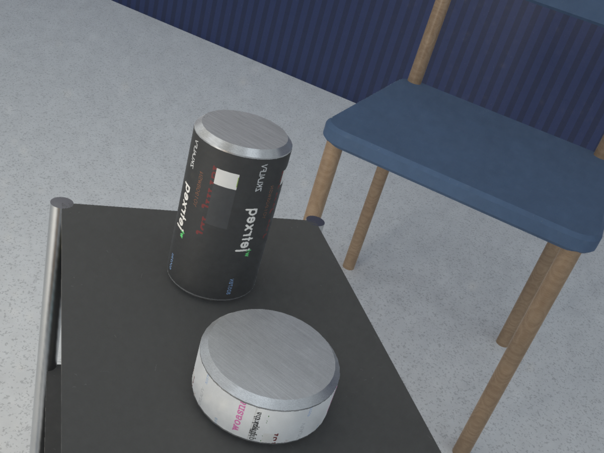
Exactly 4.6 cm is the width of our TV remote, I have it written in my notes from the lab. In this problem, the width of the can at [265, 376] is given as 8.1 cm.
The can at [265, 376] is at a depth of 38.2 cm.
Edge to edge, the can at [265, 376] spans 8.1 cm.
